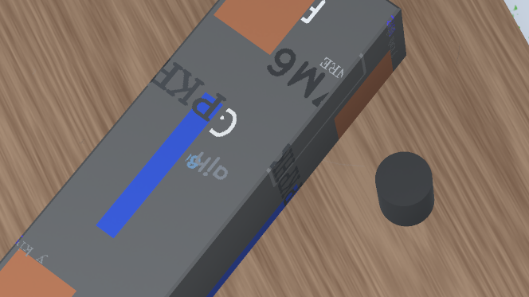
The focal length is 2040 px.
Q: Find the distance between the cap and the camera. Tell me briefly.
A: About 59.2 centimetres.
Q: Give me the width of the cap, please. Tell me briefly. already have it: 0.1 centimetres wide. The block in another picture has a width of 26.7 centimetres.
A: About 1.6 centimetres, going by the photo. Is 0.1 centimetres a typo?
